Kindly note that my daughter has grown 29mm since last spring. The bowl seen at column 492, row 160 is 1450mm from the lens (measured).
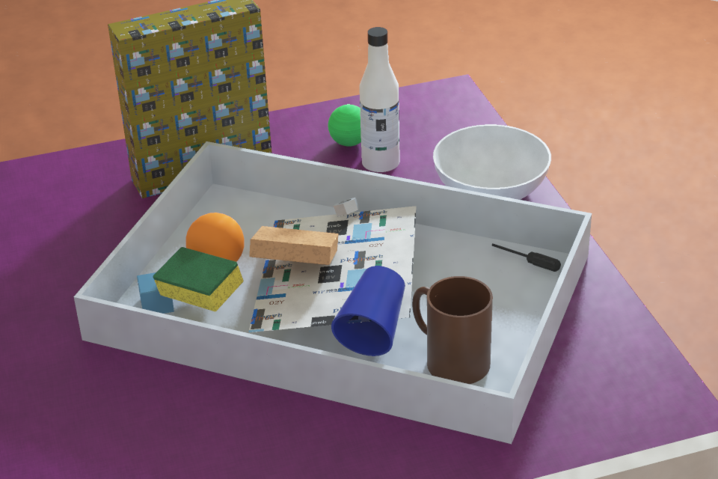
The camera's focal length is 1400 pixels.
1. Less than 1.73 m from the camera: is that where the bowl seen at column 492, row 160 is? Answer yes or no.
yes
